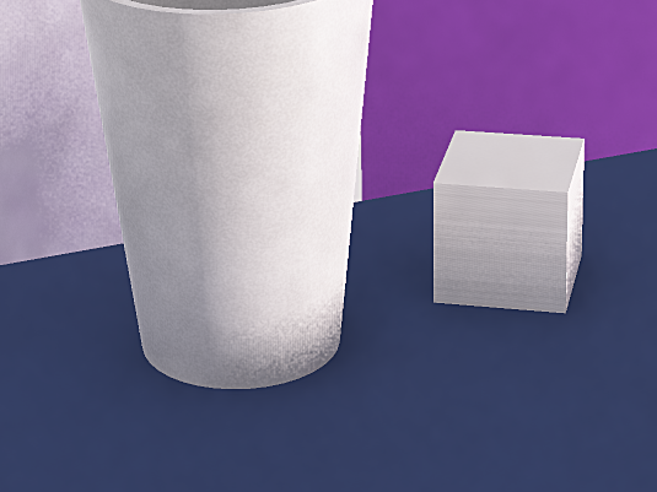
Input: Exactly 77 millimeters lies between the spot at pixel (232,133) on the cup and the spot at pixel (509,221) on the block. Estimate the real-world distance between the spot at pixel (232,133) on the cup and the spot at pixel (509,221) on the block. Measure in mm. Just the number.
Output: 77
